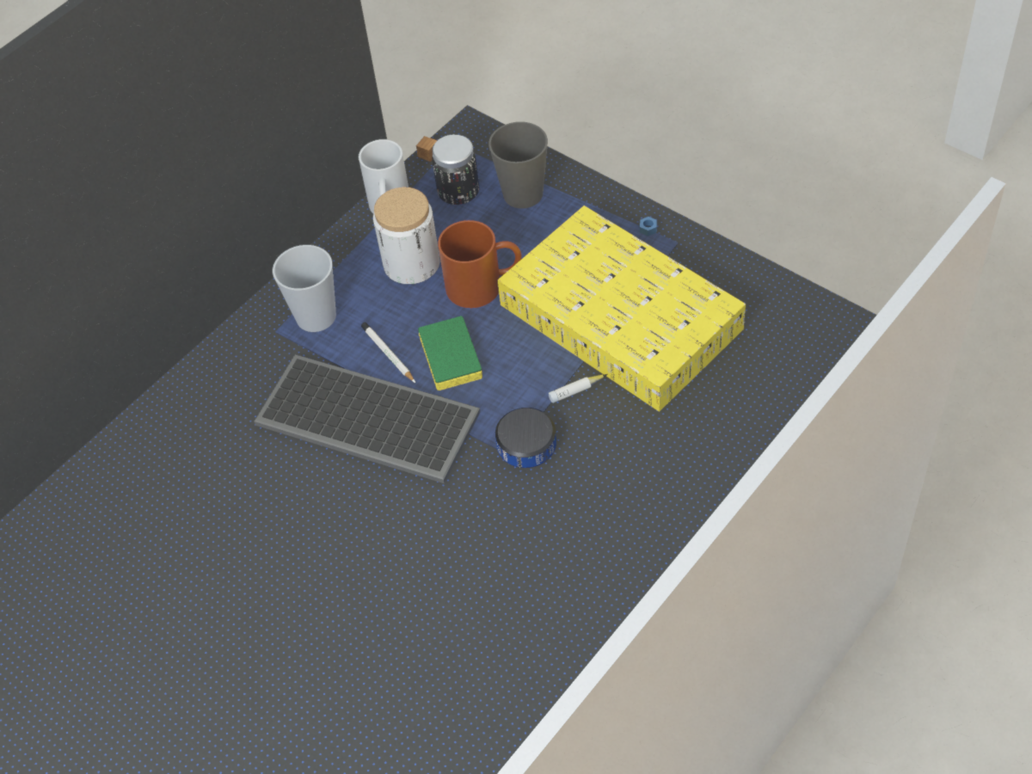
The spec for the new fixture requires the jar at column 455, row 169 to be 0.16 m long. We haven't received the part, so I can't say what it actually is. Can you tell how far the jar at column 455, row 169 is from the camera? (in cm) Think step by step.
Physical size ≈ 11.1 cm
Edge pixels: (450, 135), (459, 204)
Size in the image = √((459 − 450)² + (204 − 135)²) = 70 px
Focal length ≈ 1480 px
Distance from the camera = focal length × physical size / size in the image = 1480 × 11.1 / 70 = 234.7 cm
